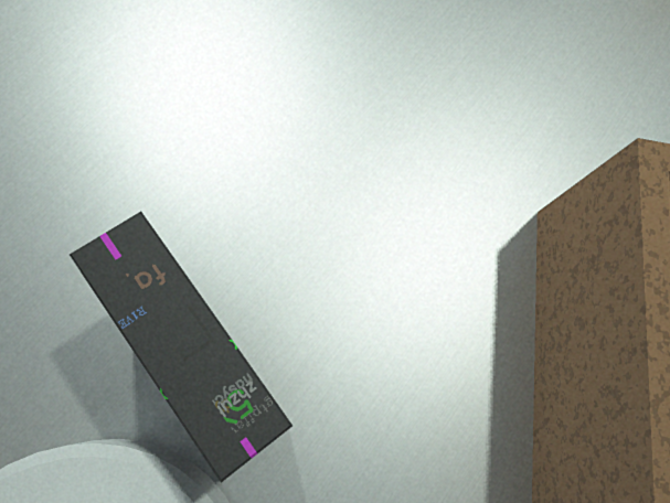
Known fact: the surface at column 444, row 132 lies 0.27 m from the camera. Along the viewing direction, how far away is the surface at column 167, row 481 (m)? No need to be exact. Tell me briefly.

0.18 m from the camera.

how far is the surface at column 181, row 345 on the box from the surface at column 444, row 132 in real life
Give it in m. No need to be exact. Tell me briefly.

0.18 m

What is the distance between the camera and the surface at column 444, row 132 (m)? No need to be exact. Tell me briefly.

That's 0.27 m.

